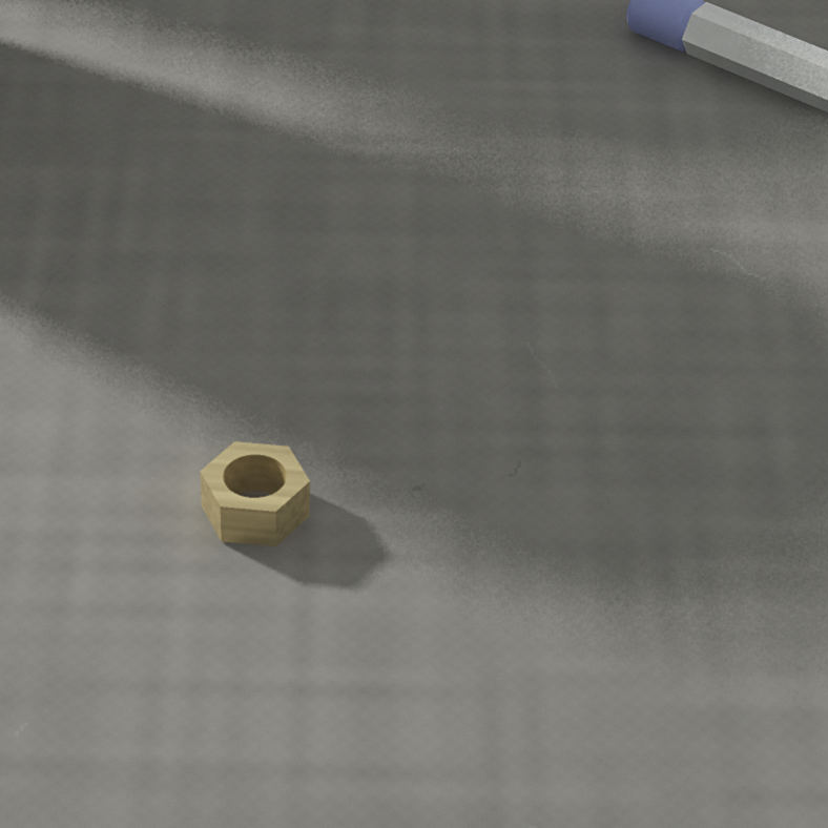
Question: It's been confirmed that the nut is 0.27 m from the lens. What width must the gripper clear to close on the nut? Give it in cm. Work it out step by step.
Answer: Depth = 27.0 cm (from the question)
Edges: (201, 493), (309, 493)
Size in the image = 309 - 201 = 108 px
Focal length ~ 2520 px
Actual size = depth * size in the image / focal length = 27.0 * 108 / 2520 = 1.2 cm
